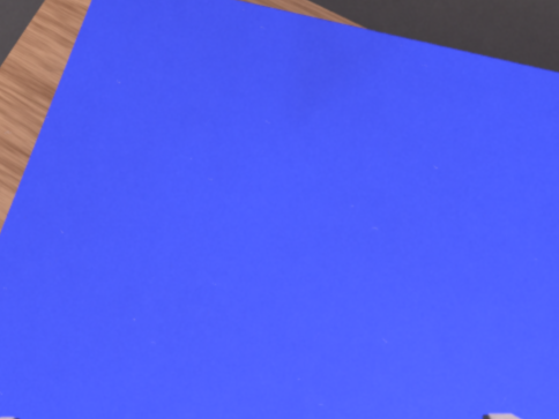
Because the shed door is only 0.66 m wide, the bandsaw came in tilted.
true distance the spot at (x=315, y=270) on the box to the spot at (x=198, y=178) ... 0.05 m.
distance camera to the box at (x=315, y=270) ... 0.19 m.
